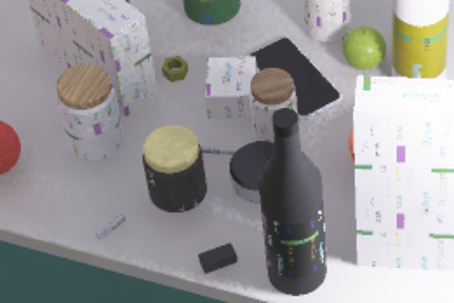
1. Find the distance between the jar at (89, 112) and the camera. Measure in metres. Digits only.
2.06
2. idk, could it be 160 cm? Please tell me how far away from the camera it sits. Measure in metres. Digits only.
2.06
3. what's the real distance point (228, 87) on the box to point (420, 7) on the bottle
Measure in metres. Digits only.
0.29
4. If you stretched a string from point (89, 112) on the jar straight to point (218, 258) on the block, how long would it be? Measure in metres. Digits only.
0.26
